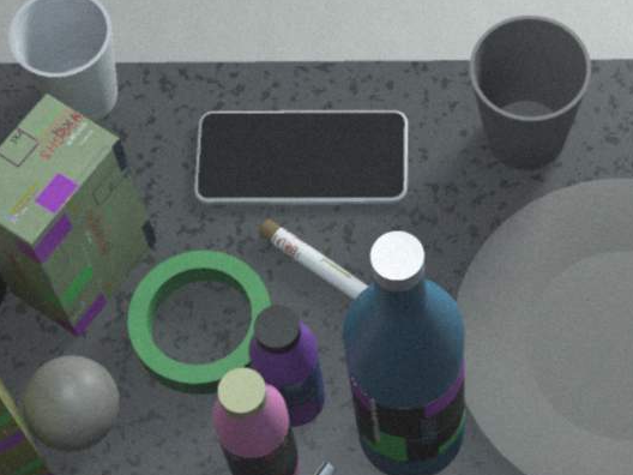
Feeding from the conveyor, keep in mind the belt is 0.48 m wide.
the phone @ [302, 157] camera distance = 1.4 m
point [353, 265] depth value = 1.36 m
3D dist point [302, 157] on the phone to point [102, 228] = 0.18 m
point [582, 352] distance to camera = 1.32 m
